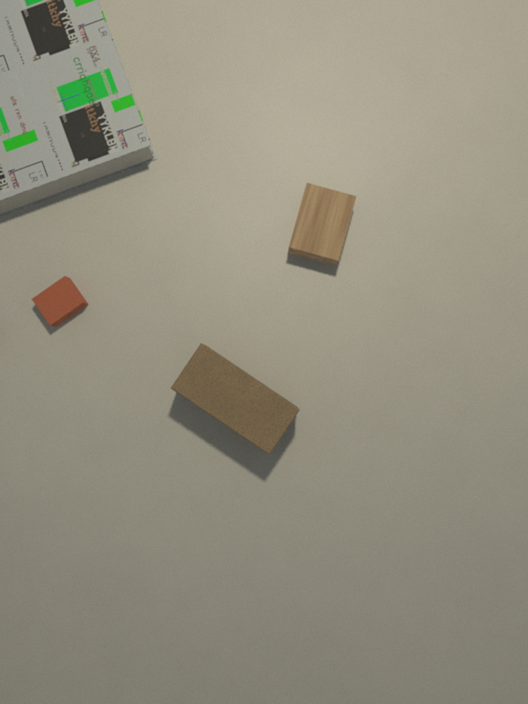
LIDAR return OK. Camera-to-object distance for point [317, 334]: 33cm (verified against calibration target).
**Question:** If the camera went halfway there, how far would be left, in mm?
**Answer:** 165

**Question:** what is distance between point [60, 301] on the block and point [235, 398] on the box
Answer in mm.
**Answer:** 117

